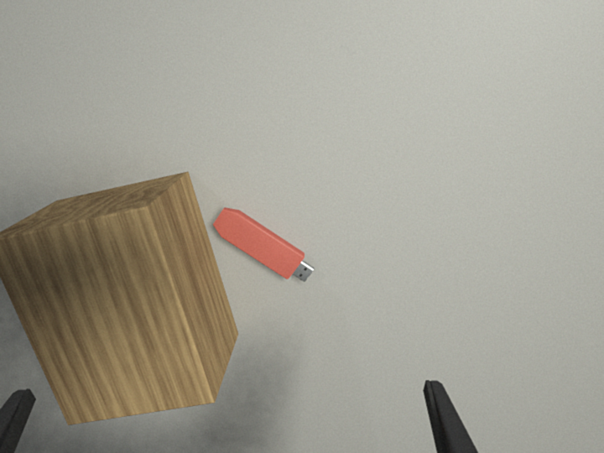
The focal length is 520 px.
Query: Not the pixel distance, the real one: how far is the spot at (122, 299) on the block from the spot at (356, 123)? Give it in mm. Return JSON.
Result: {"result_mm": 113}
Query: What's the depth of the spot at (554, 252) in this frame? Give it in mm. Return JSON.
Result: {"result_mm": 222}
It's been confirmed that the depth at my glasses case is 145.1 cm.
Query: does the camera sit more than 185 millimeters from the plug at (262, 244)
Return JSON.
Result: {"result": true}
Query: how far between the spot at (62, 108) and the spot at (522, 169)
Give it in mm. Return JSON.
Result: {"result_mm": 191}
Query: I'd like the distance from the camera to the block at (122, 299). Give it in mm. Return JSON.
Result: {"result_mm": 185}
